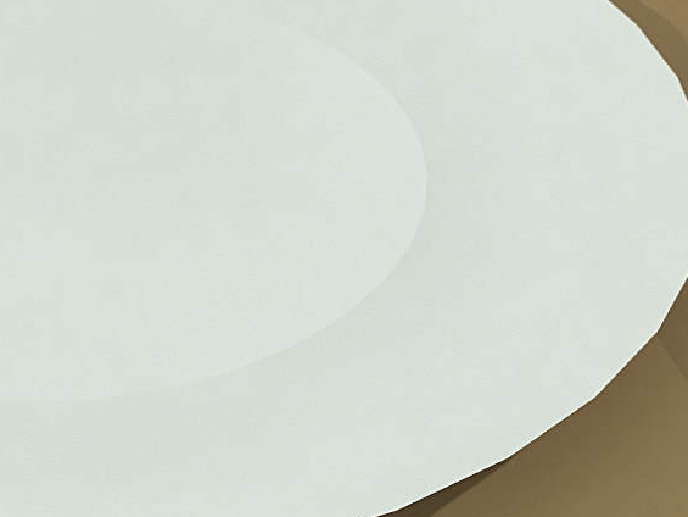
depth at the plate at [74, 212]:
426 mm
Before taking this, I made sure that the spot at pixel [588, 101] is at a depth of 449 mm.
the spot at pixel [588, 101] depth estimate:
449 mm
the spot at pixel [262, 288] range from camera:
407 mm
